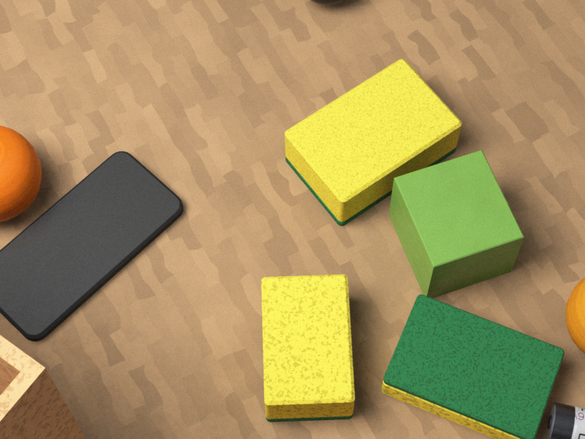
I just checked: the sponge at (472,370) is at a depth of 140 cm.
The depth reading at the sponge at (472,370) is 140 cm.
